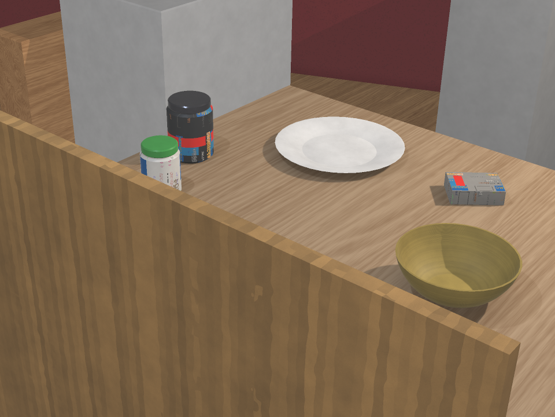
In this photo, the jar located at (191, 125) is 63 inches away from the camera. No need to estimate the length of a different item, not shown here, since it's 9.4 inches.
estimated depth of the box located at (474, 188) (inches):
59.8
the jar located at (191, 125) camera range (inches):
63
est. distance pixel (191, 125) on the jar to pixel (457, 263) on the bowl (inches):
22.2
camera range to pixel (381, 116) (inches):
73.1
